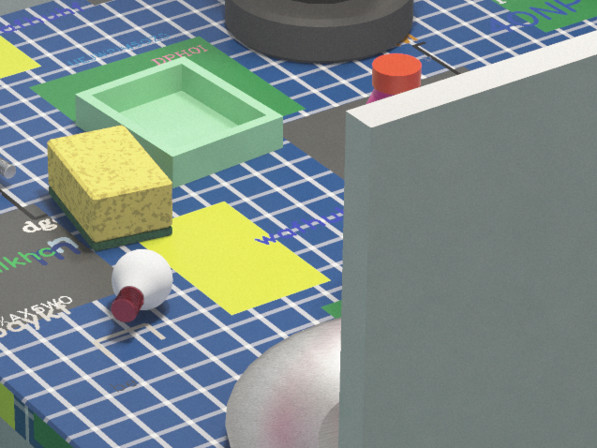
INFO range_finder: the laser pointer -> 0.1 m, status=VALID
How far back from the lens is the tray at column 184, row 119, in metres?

About 2.25 m

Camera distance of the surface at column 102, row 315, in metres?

About 2.03 m

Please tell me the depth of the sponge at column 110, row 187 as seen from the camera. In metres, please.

About 2.09 m

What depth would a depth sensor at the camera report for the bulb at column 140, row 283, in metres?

About 2.01 m

